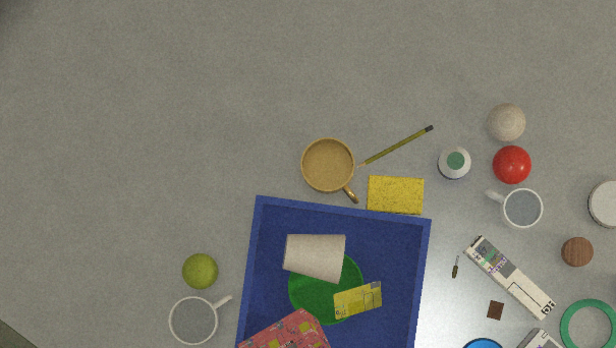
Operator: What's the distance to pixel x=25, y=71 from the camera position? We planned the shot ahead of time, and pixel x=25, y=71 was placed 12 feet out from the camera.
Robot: 12 feet
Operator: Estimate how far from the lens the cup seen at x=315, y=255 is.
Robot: 12 feet
